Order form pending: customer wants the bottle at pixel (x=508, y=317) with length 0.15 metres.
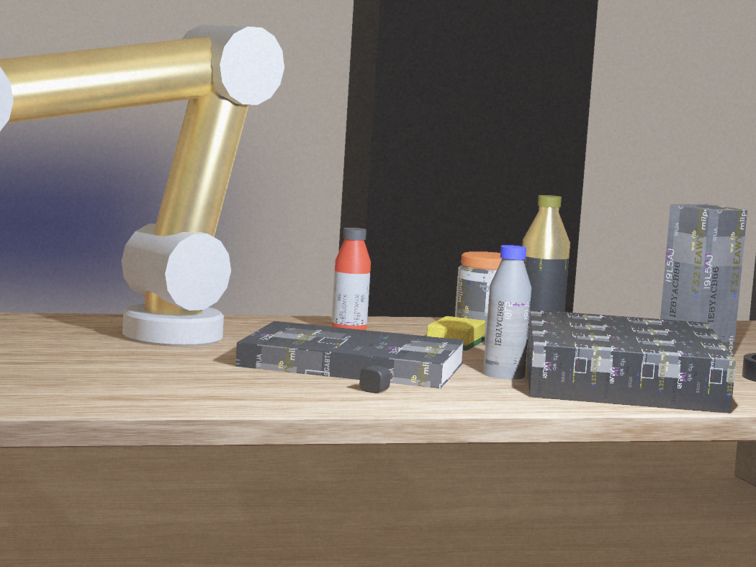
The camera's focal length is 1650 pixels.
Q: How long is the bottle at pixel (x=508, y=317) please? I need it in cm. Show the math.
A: Distance from the camera ≈ 194.7 cm
Endpoints: (503, 378), (513, 246)
Span in the image = √((513 − 503)² + (378 − 246)²) = 132 px
Actual span = distance from the camera × span in the image ÷ focal length = 194.7 × 132 ÷ 1650 = 15.6 cm
